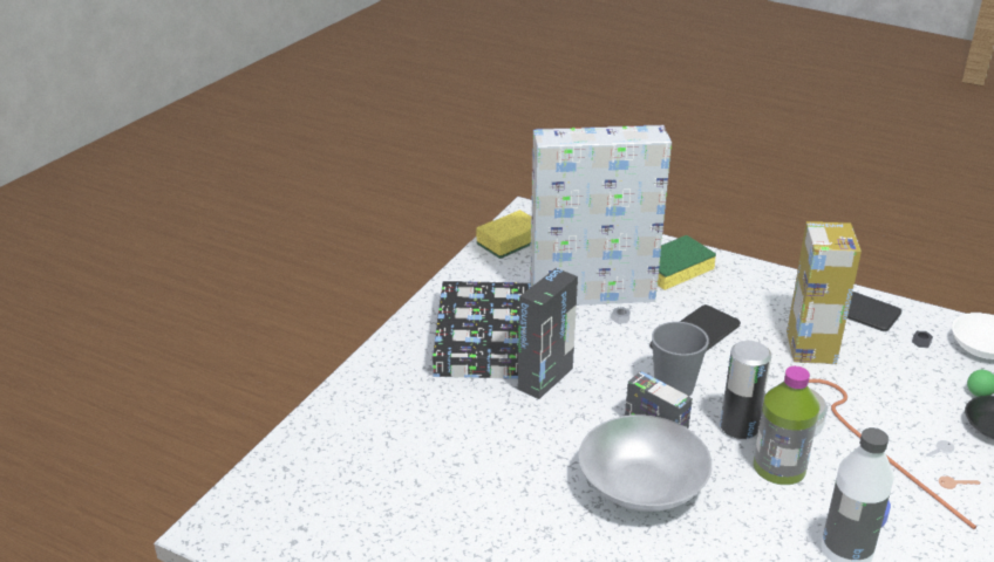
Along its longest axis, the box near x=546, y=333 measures 0.18 meters.
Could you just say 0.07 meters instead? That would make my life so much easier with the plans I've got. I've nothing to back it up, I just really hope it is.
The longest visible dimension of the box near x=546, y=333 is 0.18 meters.
